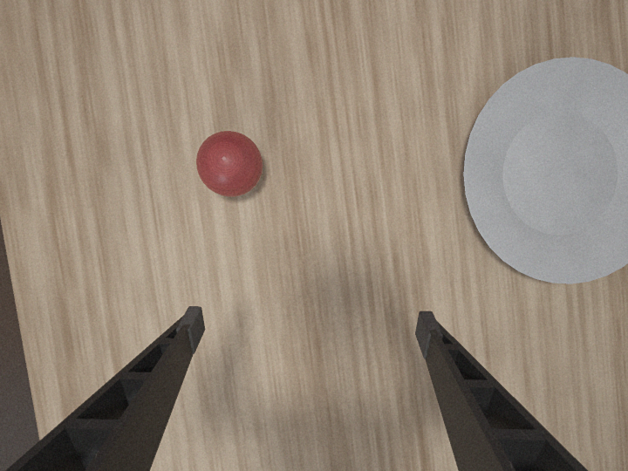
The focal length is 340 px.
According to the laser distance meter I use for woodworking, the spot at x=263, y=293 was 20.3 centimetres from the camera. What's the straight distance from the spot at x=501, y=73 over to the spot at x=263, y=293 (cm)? It comes to 19.9 cm.
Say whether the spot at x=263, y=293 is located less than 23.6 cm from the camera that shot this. yep
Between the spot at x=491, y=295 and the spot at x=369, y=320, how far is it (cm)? 8 cm
